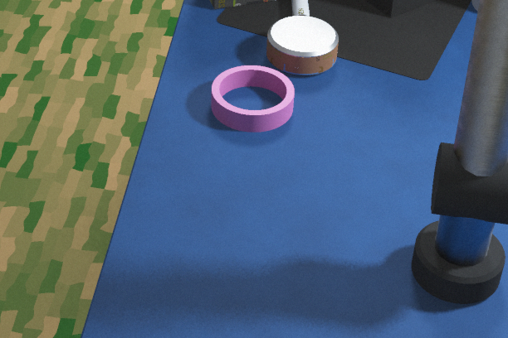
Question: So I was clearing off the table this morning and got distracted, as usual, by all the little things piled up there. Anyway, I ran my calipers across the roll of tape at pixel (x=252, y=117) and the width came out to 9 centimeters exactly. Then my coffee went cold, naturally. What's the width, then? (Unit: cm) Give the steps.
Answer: Actual span = 9.0 cm (as stated)
Answer: 9.0 cm
